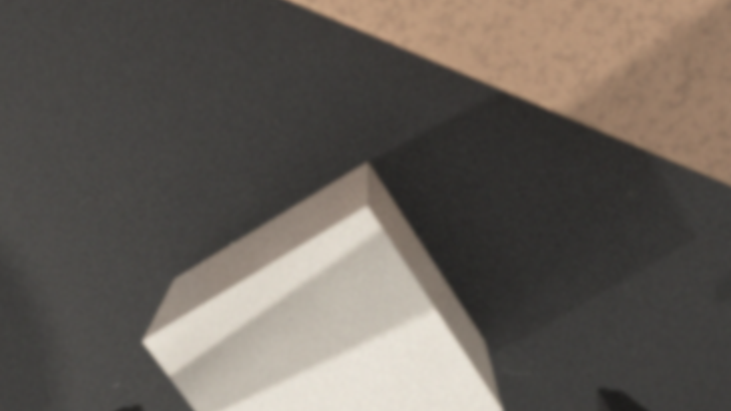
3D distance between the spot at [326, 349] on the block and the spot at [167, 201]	4.3 cm.
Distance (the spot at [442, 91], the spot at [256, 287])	4.9 cm.
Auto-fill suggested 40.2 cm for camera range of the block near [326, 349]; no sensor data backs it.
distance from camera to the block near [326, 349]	15.9 cm.
